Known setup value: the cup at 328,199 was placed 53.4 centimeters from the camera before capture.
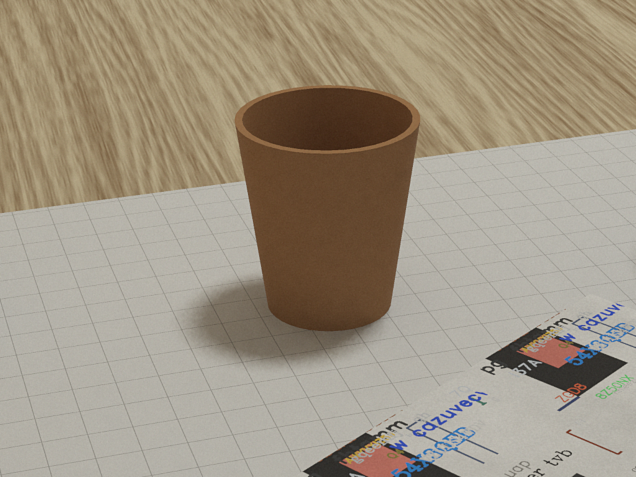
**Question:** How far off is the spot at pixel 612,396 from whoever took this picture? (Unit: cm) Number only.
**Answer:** 42.8

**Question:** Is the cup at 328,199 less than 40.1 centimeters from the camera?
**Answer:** No

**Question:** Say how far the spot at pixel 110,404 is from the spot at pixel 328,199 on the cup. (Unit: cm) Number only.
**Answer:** 9.3

